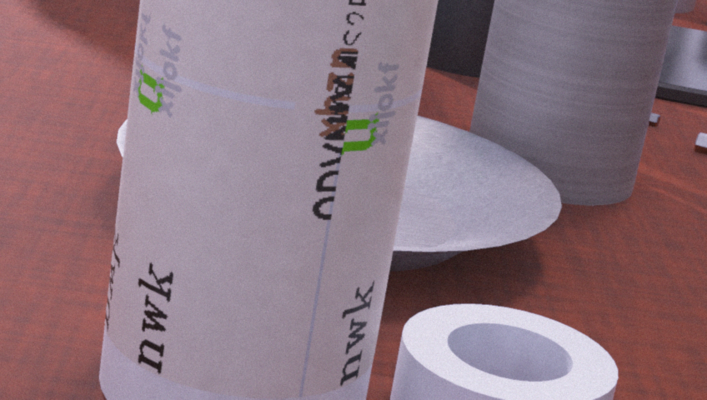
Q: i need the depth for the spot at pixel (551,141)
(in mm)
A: 541 mm
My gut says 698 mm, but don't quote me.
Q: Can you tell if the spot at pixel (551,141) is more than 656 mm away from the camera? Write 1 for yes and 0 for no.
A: 0
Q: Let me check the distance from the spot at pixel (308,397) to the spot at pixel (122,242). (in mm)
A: 56 mm
